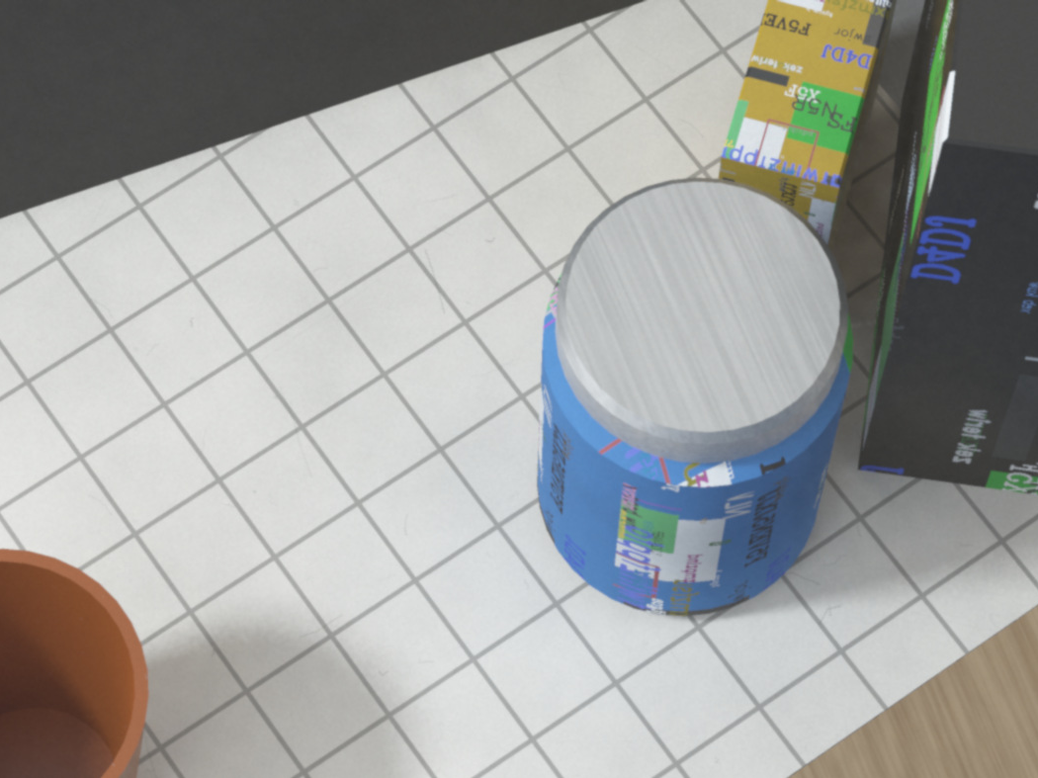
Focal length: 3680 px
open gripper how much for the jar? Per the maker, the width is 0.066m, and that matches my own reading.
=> 0.066m
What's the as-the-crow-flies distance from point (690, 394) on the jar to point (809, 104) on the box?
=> around 0.093m
